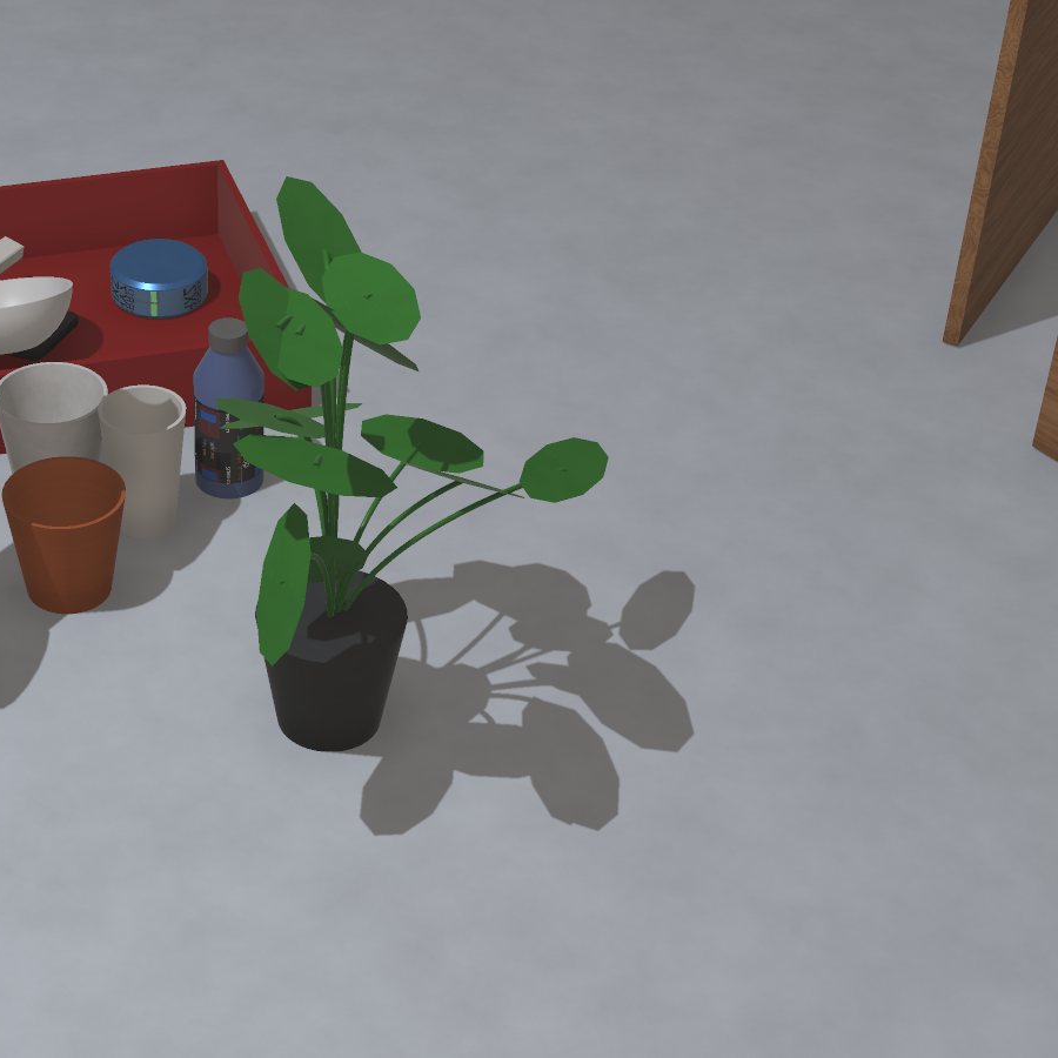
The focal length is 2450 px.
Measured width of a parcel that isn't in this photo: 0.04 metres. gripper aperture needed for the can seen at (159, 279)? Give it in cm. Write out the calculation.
Distance from the camera: about 212.7 cm
Endpoints: (111, 278), (207, 278)
Apparent span = 207 - 111 = 96 px
Physical span = distance from the camera * apparent span / focal length = 212.7 * 96 / 2450 = 8.3 cm
